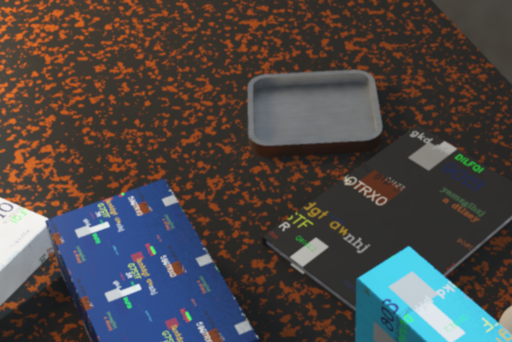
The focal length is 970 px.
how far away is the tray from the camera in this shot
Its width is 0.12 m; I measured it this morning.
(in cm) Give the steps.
Actual size = 12.0 cm (given)
Edges: (248, 116), (379, 109)
Apparent size = √((379 − 248)² + (116 − 109)²) = 131 px
Distance = focal length × actual size ÷ apparent size = 970 × 12.0 ÷ 131 = 88.9 cm
